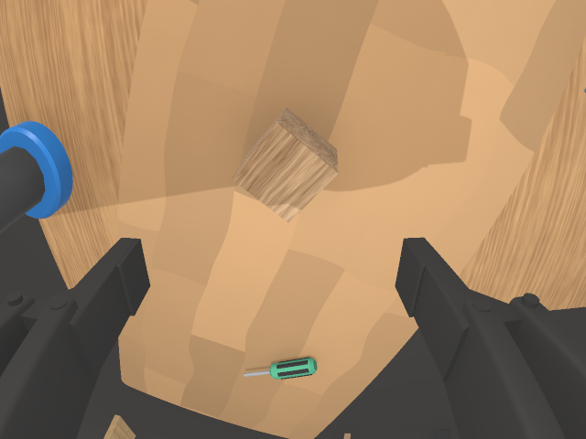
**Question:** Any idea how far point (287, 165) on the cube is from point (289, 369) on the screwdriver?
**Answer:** roughly 223 mm

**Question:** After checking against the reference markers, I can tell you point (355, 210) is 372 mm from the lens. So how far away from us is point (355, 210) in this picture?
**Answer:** That's 372 mm.

